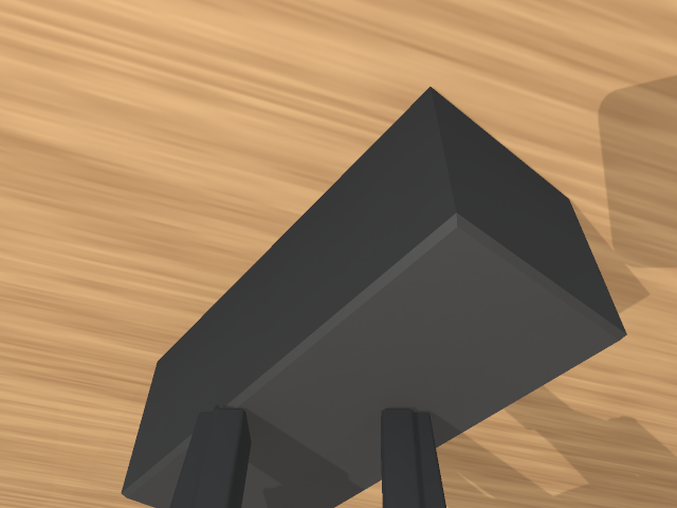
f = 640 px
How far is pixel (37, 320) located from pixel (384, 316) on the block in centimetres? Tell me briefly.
approx 11.2 centimeters
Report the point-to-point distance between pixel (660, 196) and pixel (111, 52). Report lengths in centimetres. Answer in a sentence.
My estimate is 12.3 centimeters.
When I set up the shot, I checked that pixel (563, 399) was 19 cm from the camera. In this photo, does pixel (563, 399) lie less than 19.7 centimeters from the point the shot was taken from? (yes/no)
yes
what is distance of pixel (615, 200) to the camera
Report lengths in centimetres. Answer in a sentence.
The camera is 14.1 centimeters from pixel (615, 200).
